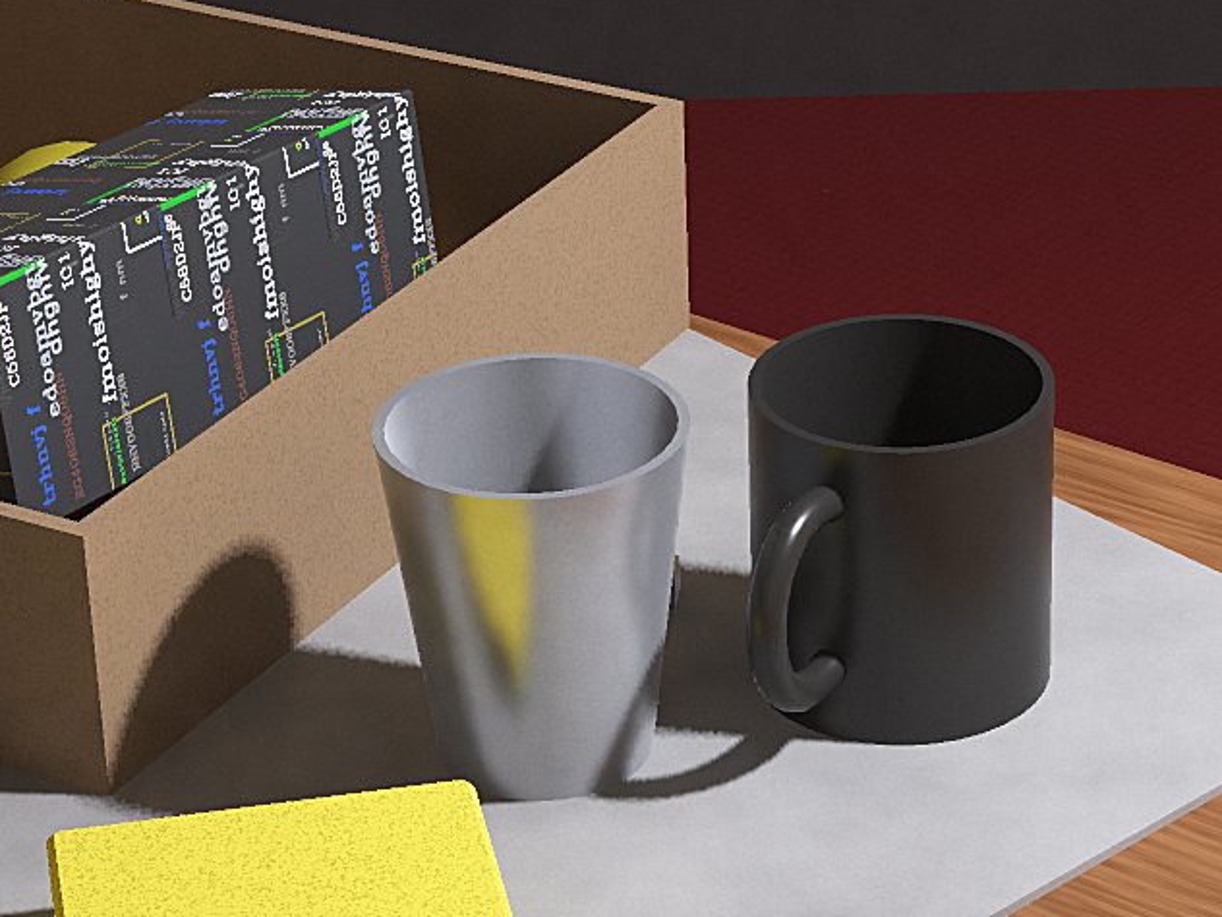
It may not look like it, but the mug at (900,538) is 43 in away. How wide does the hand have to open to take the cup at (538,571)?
About 2.6 in.
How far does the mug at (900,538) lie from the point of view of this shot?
43 in.
